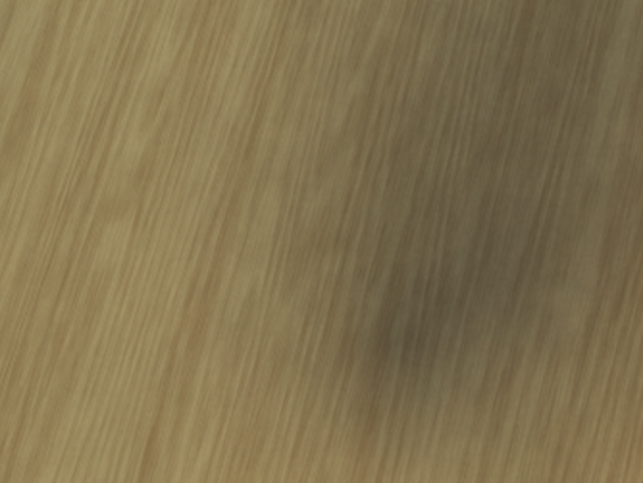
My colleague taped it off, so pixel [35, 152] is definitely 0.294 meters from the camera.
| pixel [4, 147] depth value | 0.296 meters. |
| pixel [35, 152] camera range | 0.294 meters. |
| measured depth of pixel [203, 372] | 0.265 meters. |
